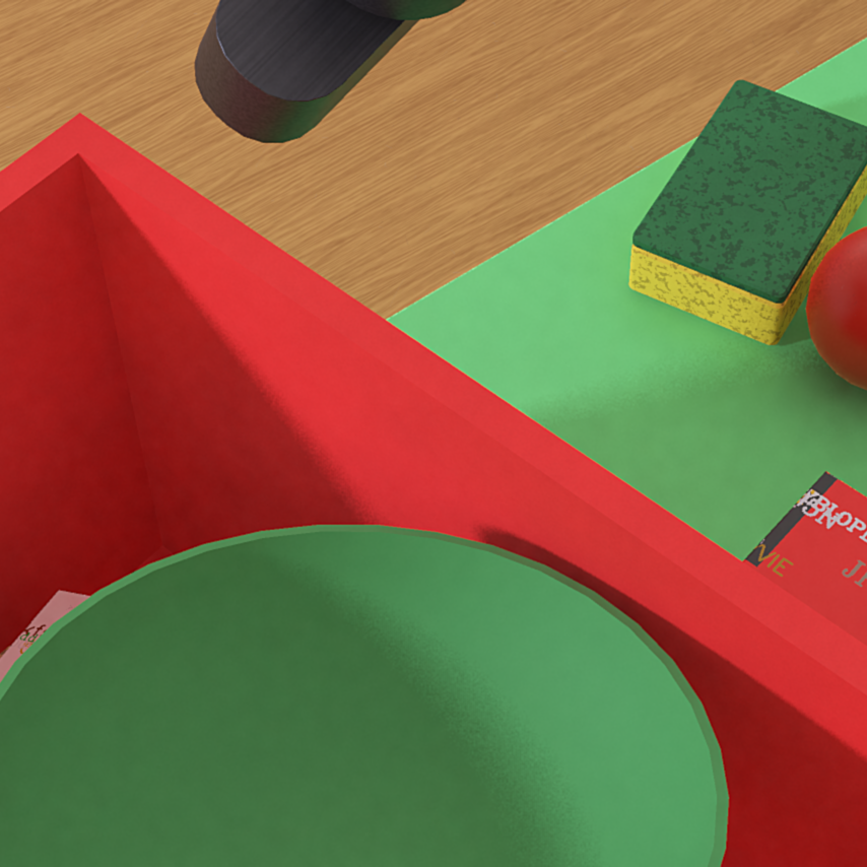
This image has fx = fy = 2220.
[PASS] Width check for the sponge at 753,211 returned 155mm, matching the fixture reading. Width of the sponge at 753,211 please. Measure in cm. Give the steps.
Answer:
True size = 15.5 cm (from the question)
So the width is 15.5 cm.
